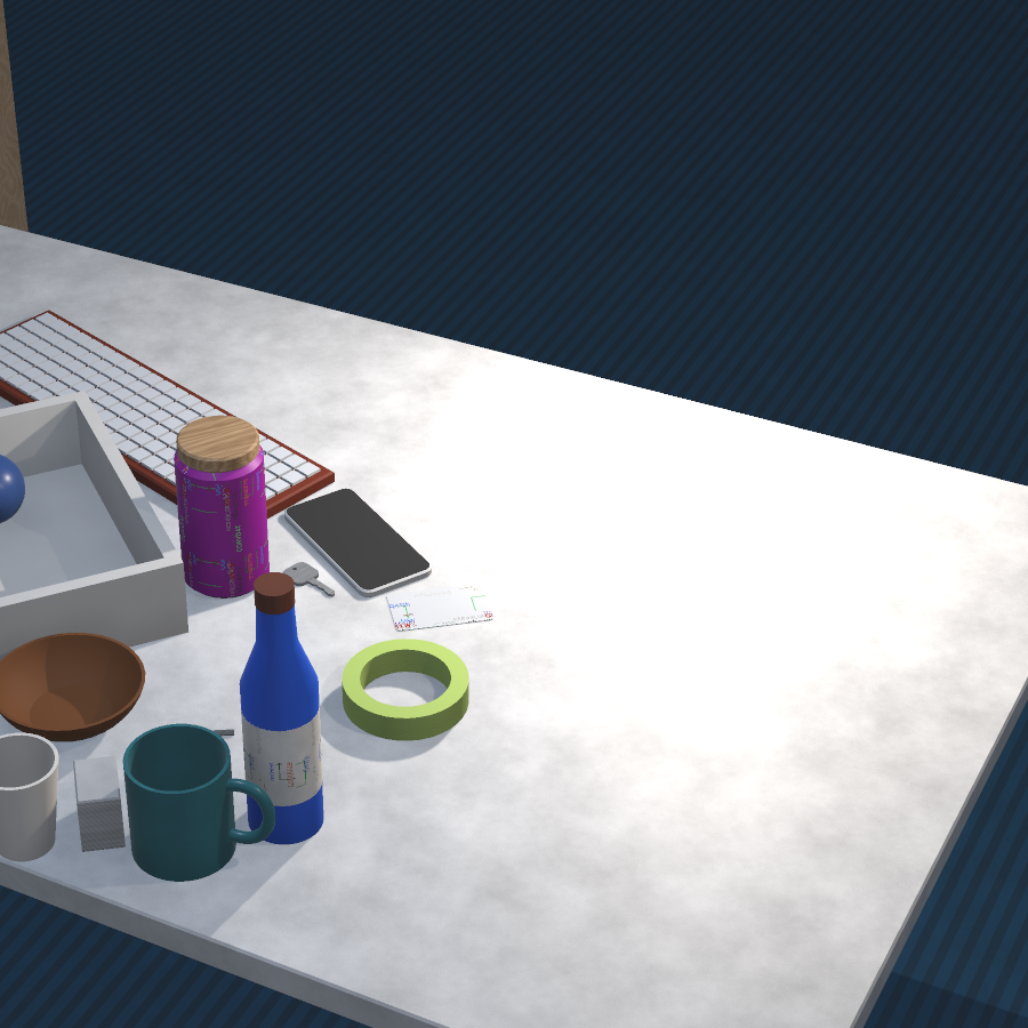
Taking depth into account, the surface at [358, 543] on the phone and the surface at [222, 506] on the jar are 0.17m apart.
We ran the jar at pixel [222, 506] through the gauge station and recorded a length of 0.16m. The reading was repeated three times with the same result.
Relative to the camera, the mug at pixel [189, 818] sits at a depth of 1.87m.
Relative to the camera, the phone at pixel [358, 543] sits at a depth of 2.25m.
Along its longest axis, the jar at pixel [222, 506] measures 0.16m.
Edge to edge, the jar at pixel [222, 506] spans 0.07m.
